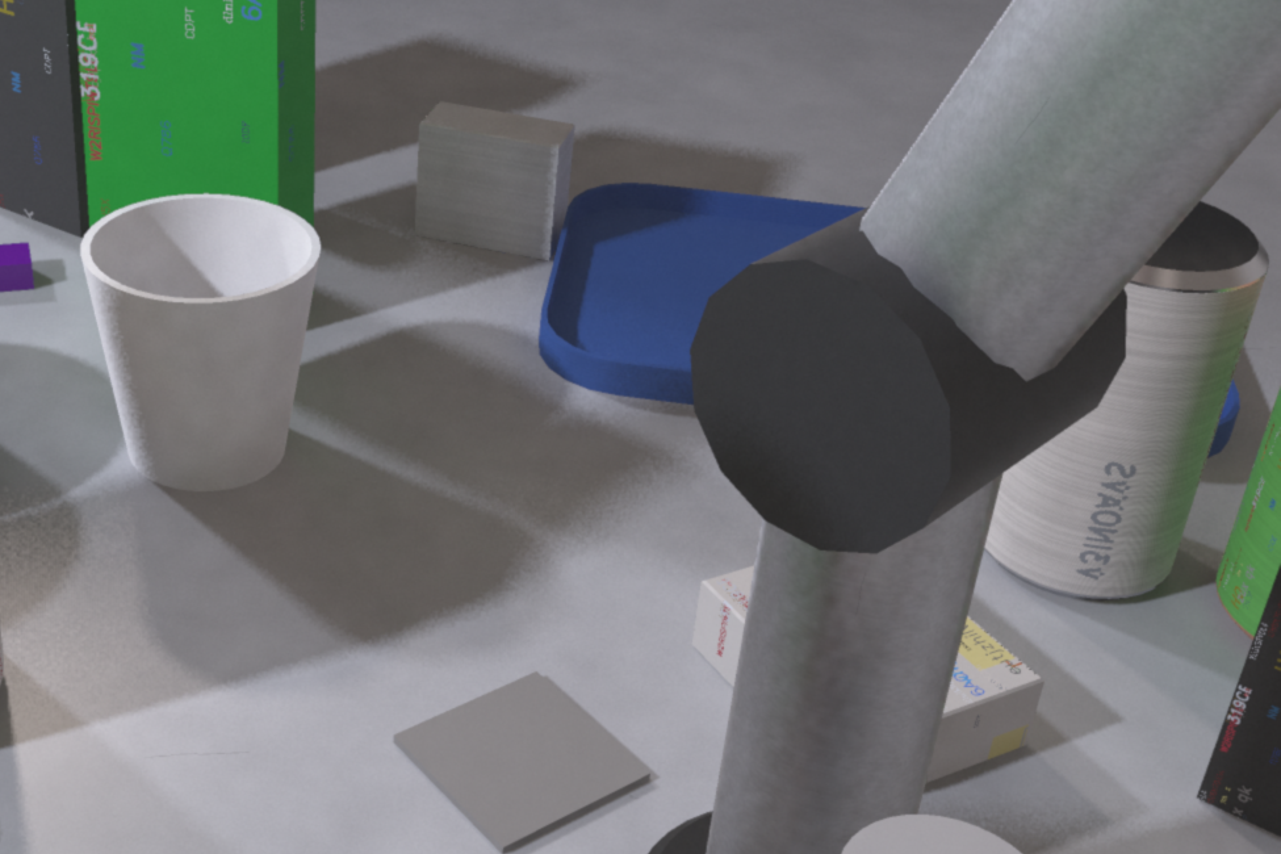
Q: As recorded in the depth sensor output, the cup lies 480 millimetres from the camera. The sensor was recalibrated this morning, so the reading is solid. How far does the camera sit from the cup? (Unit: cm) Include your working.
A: Distance from the camera ≈ 48.0 cm, as given
So the depth is 48.0 cm.
